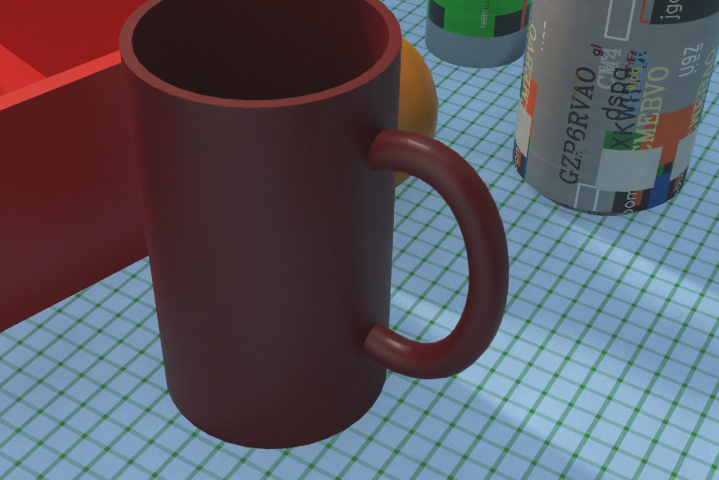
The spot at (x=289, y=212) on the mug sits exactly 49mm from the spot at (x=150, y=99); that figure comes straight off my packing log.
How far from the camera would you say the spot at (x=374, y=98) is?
297mm

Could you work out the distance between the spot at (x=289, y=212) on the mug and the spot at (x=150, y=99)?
49mm

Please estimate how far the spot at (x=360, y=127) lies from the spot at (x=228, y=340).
83mm

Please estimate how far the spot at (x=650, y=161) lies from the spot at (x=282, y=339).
192mm

